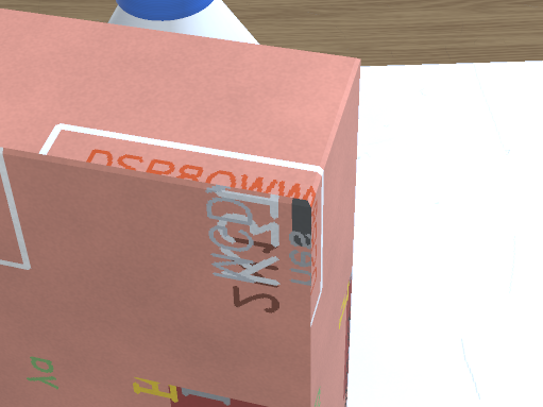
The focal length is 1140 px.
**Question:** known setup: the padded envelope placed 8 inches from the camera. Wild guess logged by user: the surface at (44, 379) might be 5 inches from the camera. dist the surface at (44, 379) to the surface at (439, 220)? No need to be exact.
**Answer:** 9 inches

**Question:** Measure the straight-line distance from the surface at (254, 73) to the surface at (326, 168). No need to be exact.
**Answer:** 1 inch

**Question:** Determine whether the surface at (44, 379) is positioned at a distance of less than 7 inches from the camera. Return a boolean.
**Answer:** False

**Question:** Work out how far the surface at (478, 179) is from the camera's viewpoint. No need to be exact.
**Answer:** 18 inches

